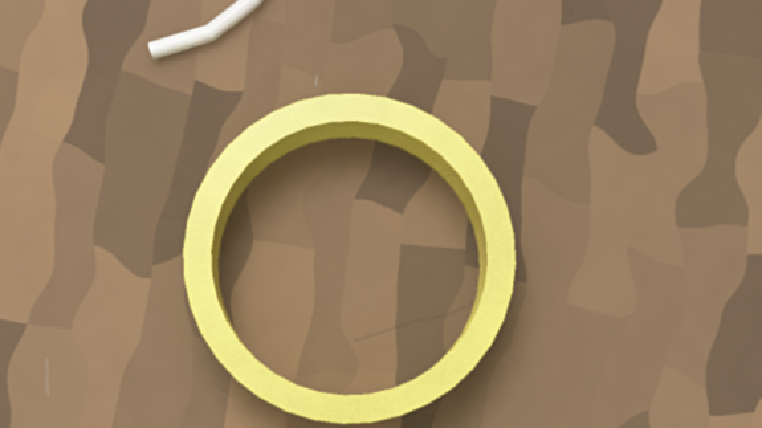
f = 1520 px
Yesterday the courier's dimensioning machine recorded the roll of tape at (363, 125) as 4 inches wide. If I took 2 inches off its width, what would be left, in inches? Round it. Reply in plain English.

It works out to 2 inches.

